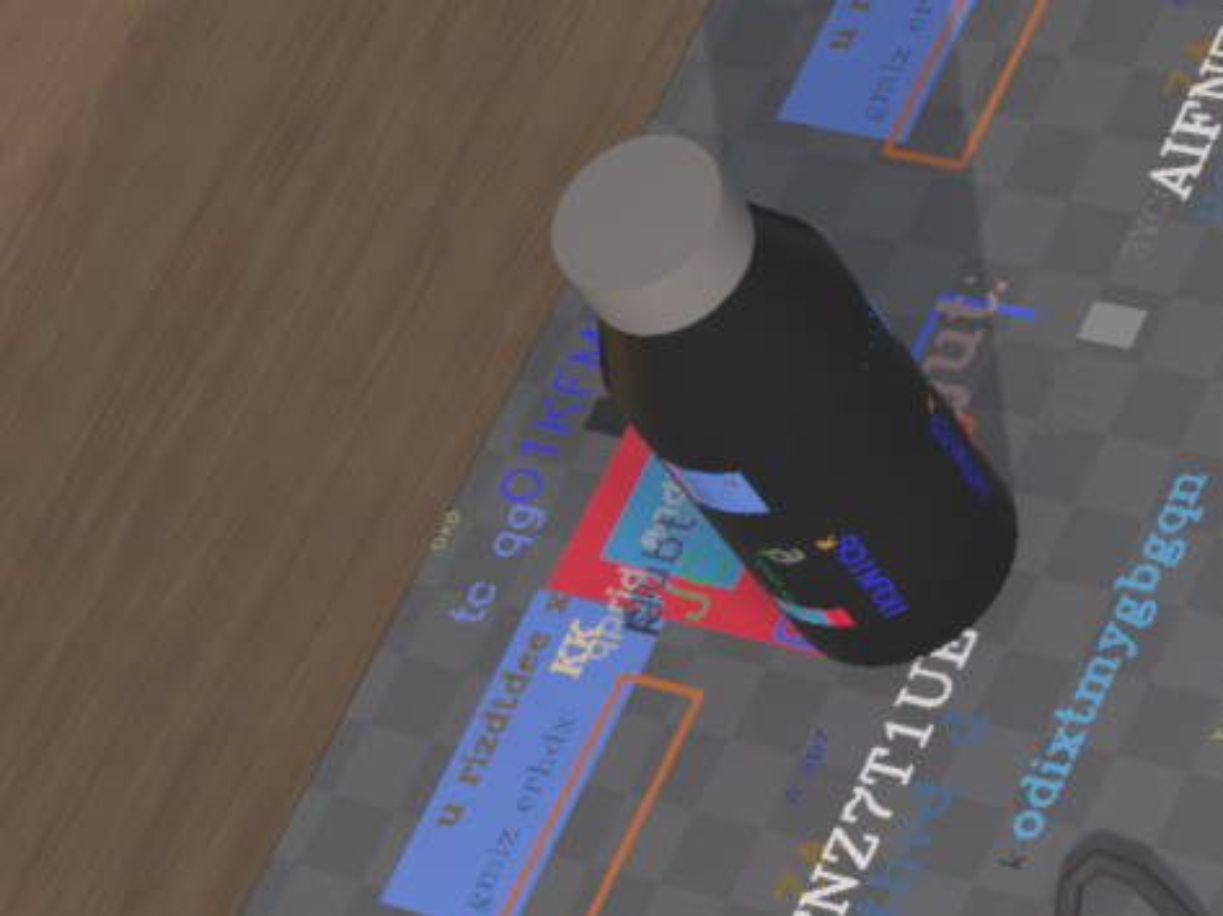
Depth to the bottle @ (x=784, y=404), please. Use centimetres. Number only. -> 101.1
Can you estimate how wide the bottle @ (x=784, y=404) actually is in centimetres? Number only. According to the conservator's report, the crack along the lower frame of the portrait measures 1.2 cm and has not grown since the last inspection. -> 4.3
